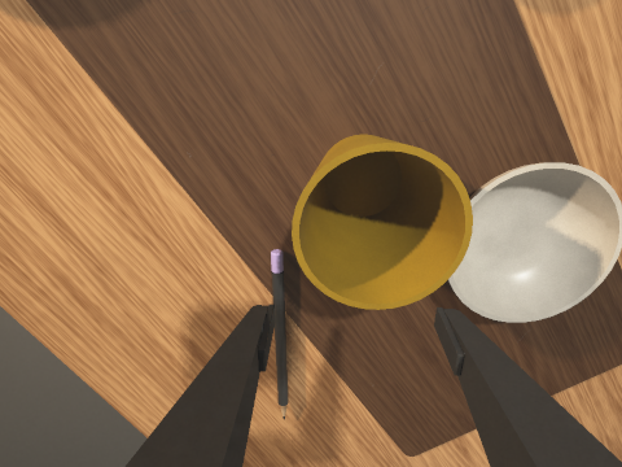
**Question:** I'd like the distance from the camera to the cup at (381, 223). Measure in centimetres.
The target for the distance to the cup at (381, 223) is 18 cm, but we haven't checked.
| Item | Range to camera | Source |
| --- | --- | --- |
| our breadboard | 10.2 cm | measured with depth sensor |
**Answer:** 23 cm

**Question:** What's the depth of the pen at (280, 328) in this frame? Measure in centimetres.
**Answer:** 27.1 cm

